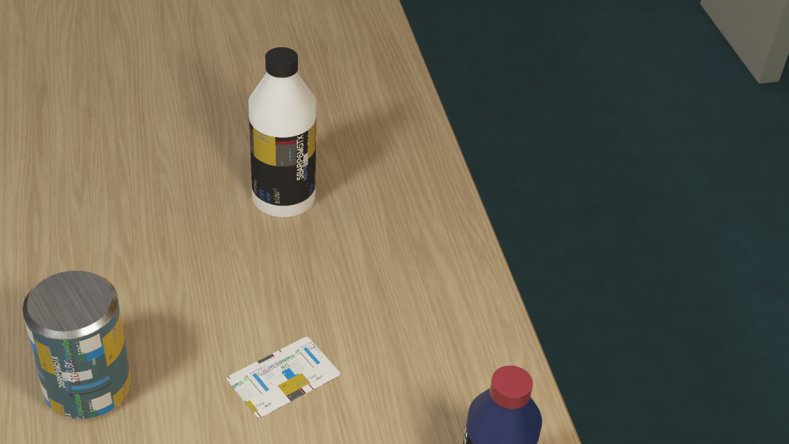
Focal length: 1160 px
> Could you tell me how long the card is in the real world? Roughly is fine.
around 8 cm
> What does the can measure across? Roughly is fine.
around 7 cm
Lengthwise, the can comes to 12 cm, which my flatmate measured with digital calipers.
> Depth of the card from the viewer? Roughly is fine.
around 97 cm
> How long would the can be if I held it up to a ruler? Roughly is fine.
12 cm
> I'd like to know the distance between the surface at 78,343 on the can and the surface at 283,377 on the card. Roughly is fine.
around 18 cm
